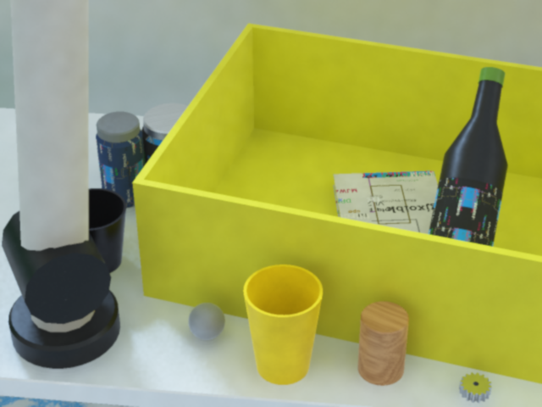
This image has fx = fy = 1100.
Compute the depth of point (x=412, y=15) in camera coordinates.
1.675 m

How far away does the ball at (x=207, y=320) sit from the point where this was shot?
1.254 m

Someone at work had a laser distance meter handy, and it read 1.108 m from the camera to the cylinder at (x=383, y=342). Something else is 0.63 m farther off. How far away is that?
1.738 m

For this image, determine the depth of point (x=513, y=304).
1.098 m

